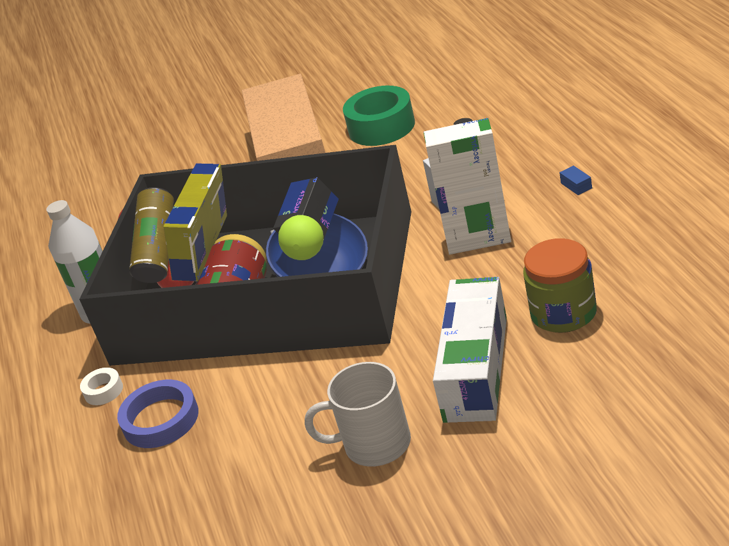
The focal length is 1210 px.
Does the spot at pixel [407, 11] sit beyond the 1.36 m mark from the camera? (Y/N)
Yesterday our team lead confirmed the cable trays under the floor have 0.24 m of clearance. Y.
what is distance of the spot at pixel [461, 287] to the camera 1.53 m.
